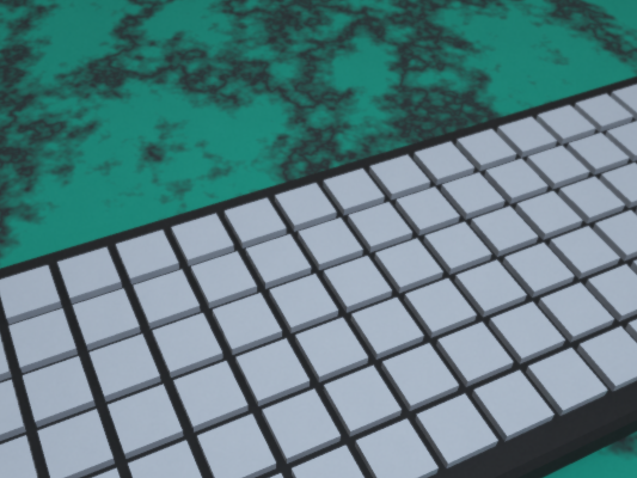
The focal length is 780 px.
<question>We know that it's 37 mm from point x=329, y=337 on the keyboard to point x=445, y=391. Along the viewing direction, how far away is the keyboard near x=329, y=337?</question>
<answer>~231 mm.</answer>
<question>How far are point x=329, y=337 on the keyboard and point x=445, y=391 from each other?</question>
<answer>37 mm.</answer>
